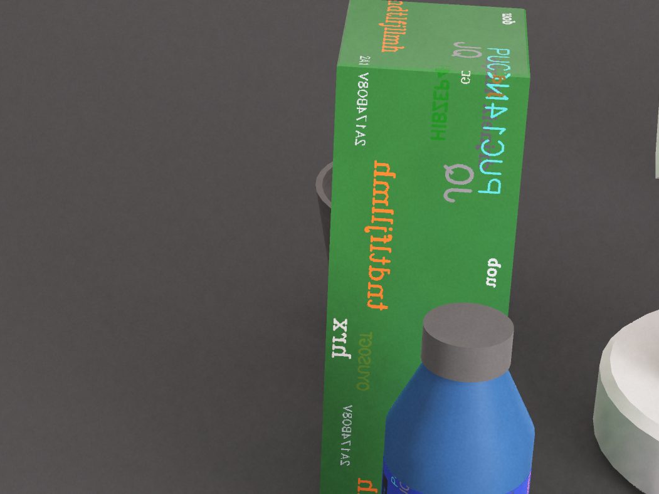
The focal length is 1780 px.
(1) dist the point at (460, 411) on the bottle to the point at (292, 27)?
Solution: About 65 centimetres apart.
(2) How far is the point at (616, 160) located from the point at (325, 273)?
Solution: Around 22.2 centimetres.
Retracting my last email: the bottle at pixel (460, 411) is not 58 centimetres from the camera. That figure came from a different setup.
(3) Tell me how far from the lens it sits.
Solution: Estimated at 58.3 centimetres.
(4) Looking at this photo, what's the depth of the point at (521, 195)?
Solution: The camera is 97.8 centimetres from the point at (521, 195).
